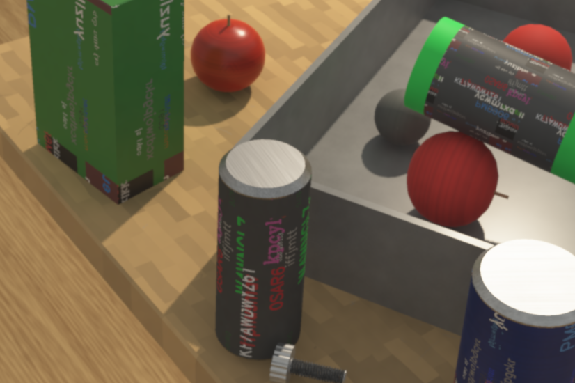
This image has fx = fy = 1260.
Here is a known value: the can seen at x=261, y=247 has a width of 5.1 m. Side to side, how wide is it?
About 5.1 centimetres, going by the photo. Is 5.1 m a typo?
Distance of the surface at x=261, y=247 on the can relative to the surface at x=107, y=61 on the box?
About 18.4 centimetres.
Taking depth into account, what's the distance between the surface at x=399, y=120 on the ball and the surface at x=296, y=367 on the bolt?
roughly 24.3 centimetres
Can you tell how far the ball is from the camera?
93 centimetres, roughly.
